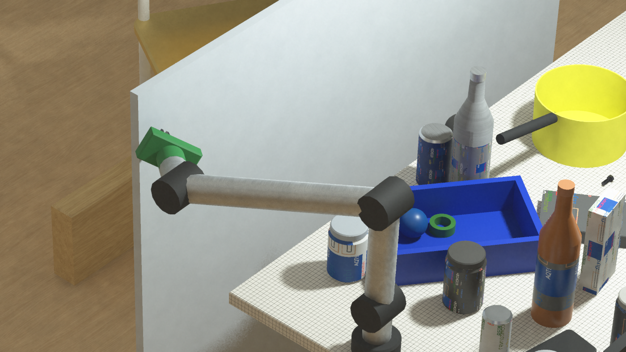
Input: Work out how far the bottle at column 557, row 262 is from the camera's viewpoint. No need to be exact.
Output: Estimated at 4.2 m.
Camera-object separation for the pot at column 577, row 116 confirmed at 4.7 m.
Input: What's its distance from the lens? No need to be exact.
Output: Depth: 4.7 m.
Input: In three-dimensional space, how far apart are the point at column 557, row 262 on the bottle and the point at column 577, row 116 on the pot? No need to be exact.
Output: It comes to 0.7 m.
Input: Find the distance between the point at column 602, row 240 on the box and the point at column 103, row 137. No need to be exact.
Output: 2.1 m
